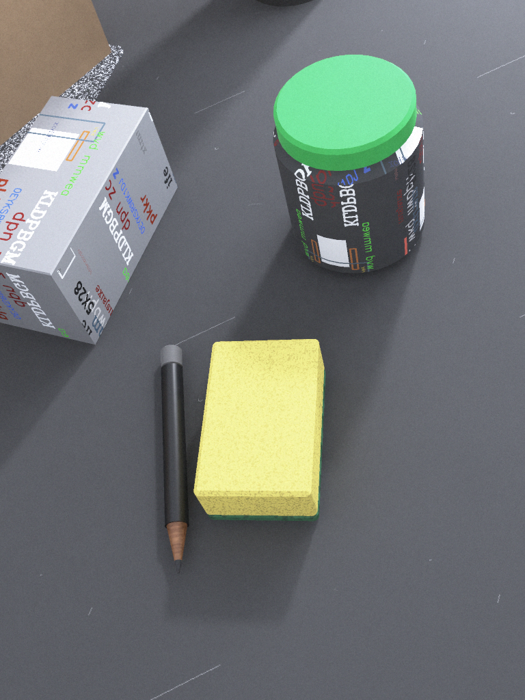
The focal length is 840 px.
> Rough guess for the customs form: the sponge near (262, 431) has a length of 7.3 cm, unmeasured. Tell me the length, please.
9.1 cm
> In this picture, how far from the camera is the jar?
41.4 cm
